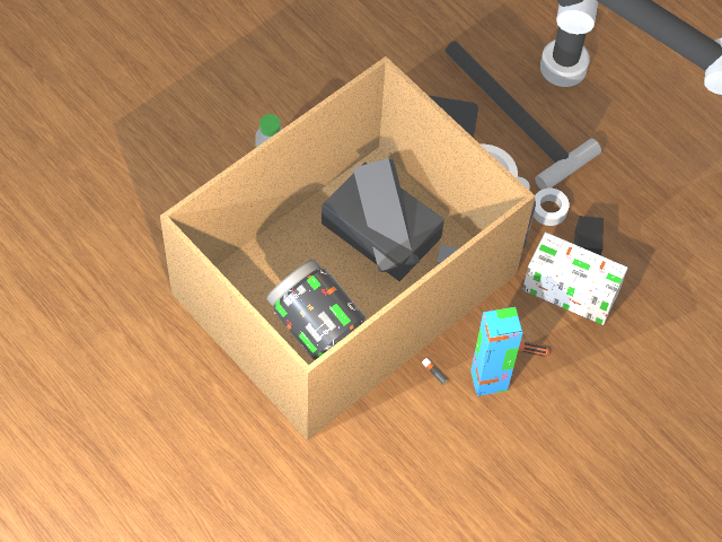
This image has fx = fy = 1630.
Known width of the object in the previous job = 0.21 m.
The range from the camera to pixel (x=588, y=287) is 2.28 m.
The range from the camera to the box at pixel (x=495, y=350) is 2.16 m.
